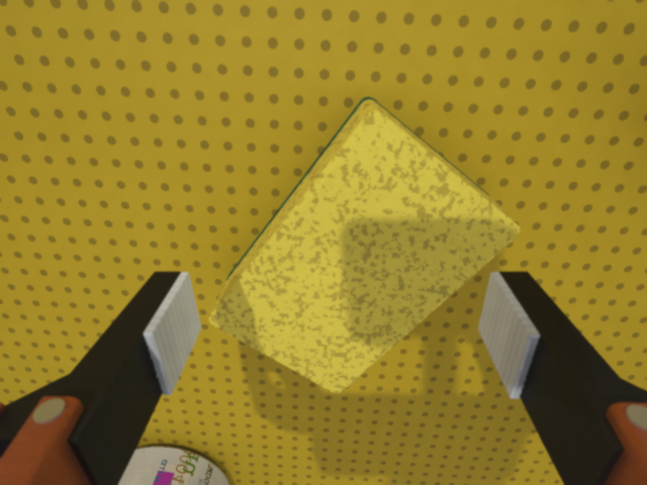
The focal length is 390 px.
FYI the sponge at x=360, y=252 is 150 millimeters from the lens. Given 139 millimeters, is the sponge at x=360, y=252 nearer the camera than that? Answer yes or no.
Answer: No
